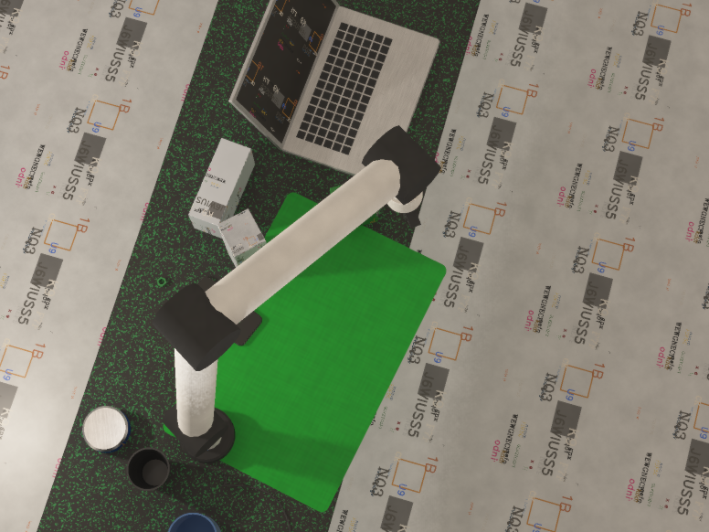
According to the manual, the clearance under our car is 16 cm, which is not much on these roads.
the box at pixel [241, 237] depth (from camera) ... 219 cm
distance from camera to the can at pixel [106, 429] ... 228 cm
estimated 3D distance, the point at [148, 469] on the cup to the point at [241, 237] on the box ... 48 cm
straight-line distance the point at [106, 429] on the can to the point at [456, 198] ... 121 cm
